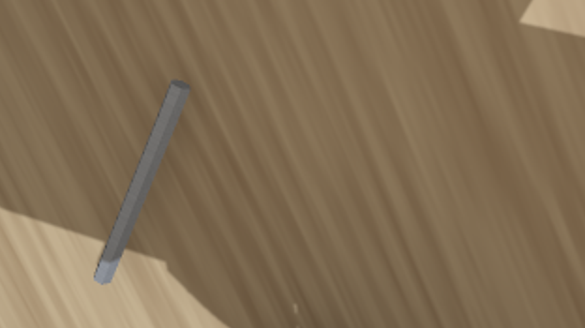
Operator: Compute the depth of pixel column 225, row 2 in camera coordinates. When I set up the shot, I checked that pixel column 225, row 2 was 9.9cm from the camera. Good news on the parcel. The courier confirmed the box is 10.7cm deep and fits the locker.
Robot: 9.9cm
